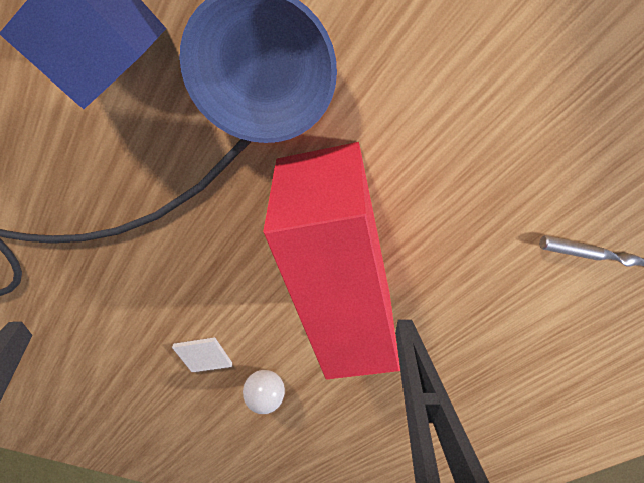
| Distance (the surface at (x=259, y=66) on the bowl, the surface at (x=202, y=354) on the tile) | 29.9 cm |
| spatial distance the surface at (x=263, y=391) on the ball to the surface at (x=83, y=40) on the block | 34 cm |
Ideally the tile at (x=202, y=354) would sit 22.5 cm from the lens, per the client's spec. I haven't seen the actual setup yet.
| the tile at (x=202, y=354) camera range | 44.8 cm |
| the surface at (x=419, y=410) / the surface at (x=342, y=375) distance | 25.6 cm |
